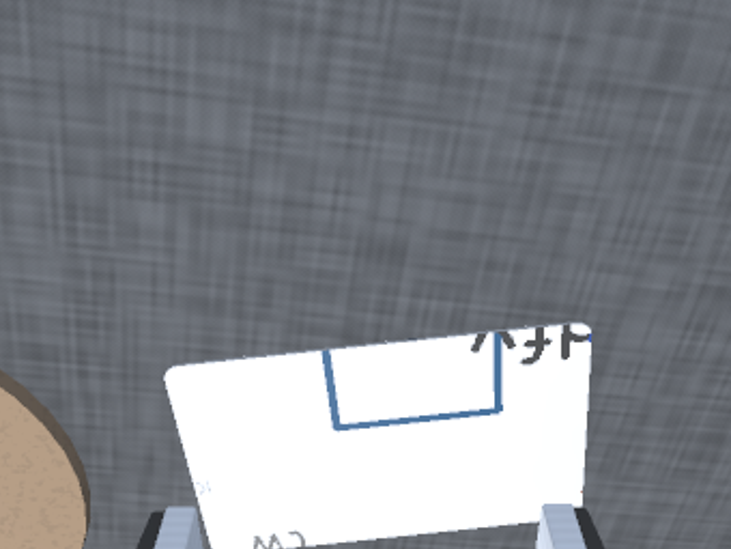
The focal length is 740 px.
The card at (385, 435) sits 15.9 cm from the camera.
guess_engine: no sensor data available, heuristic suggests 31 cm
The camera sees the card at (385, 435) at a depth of 15.9 cm.
